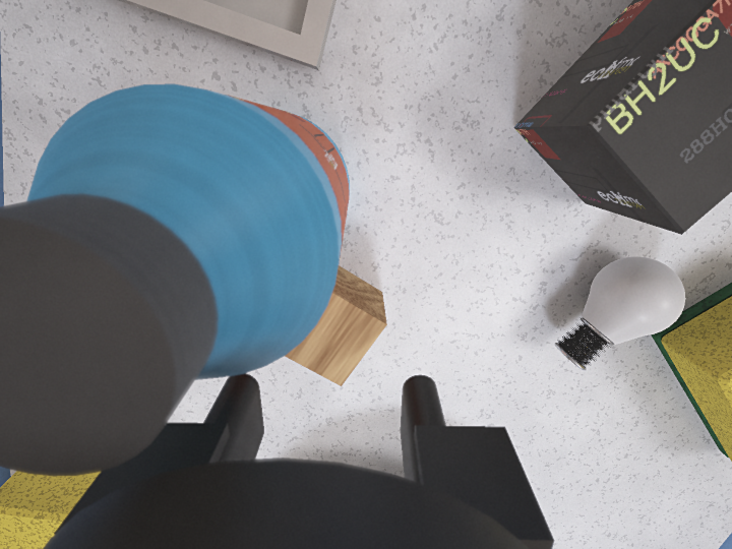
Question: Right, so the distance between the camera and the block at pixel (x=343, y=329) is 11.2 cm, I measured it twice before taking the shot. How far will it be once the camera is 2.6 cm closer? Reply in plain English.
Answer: That comes to 8.6 cm.

